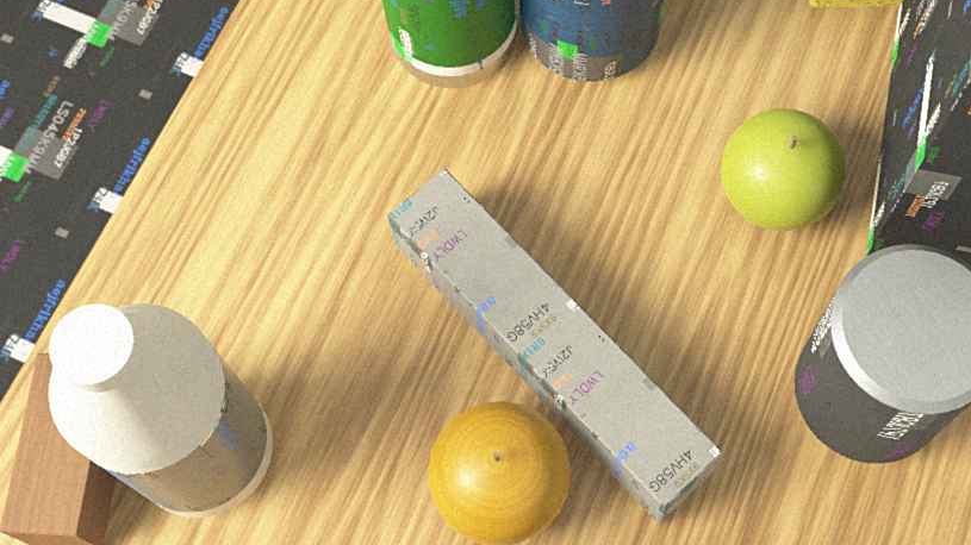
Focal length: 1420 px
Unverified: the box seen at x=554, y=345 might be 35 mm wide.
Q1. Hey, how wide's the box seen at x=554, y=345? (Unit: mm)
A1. 44 mm.

